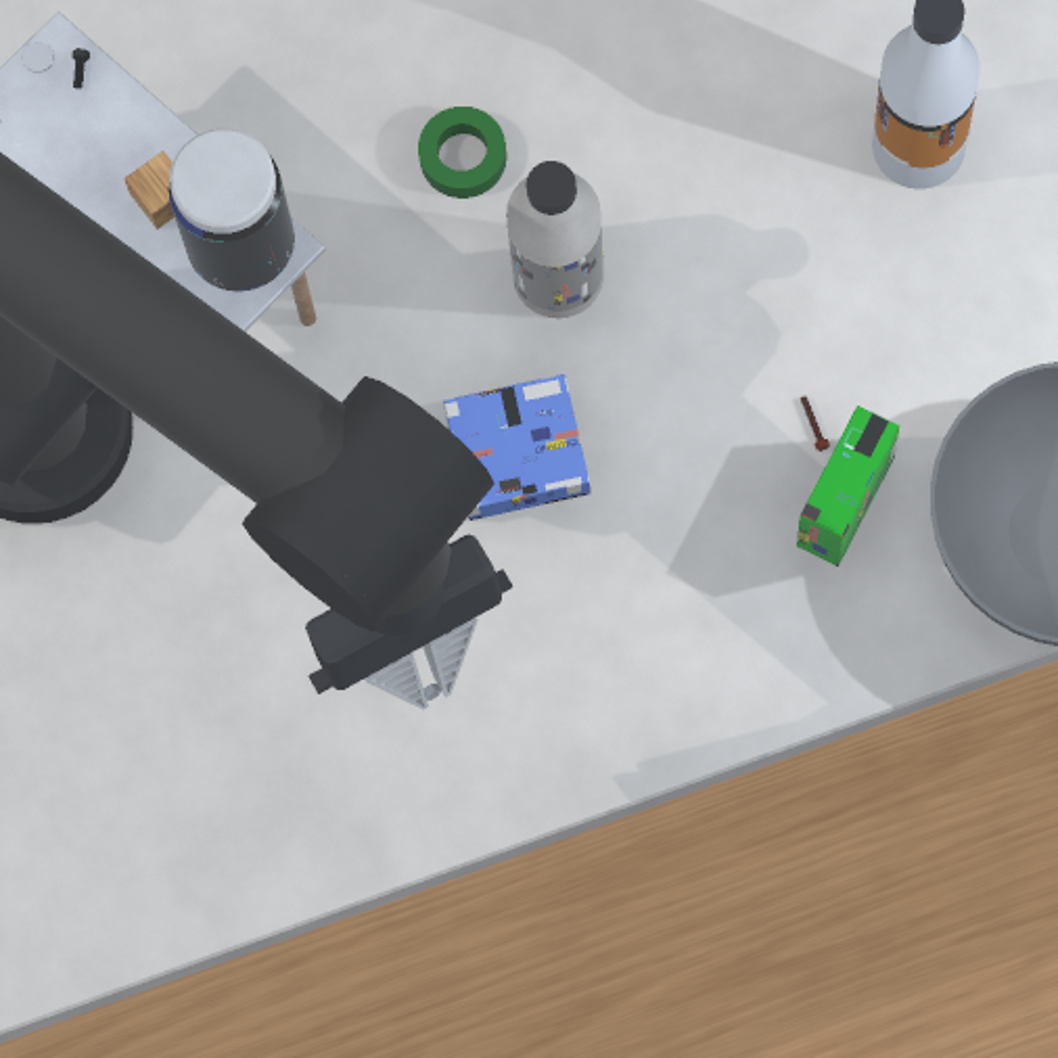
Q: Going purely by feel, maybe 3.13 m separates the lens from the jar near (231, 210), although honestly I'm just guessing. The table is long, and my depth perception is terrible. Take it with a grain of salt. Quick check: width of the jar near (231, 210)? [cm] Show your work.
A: Distance from the camera ≈ 252.8 cm
Edges: (178, 224), (283, 196)
Size in the image = √((283 − 178)² + (224 − 196)²) = 109 px
Focal length ≈ 4410 px
Real size = distance from the camera × size in the image / focal length = 252.8 × 109 / 4410 = 6.2 cm
